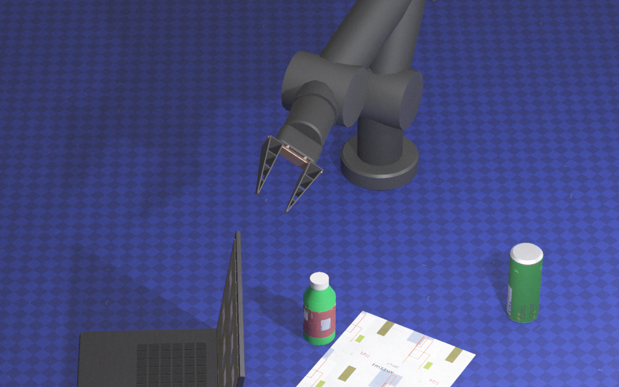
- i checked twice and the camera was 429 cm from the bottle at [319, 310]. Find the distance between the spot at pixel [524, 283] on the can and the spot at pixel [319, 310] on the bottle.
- Approximately 37 cm.
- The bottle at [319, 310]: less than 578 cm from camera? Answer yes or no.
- Yes.
